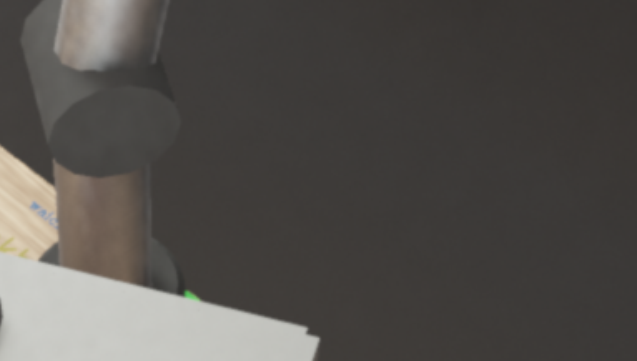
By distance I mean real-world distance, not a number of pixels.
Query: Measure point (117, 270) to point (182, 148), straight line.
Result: I'd say 327 mm.
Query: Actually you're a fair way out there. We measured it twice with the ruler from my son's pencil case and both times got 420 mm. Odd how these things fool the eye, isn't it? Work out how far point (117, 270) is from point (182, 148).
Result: From what you told me, 420 mm.
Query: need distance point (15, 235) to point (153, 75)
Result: It comes to 321 mm.
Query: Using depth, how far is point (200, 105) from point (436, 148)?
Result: It comes to 272 mm.
